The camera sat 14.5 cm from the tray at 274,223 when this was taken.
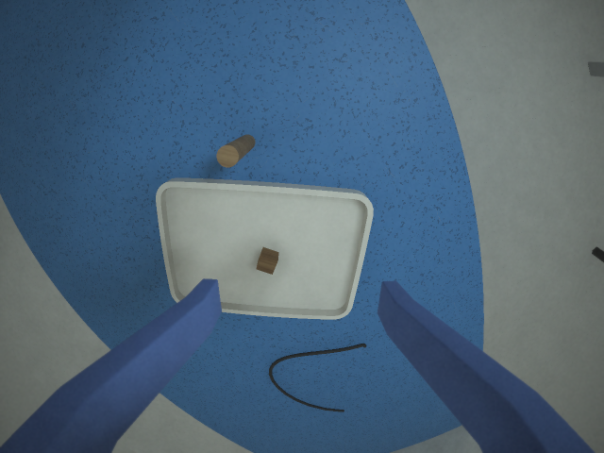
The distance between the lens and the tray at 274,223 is 14.5 cm.
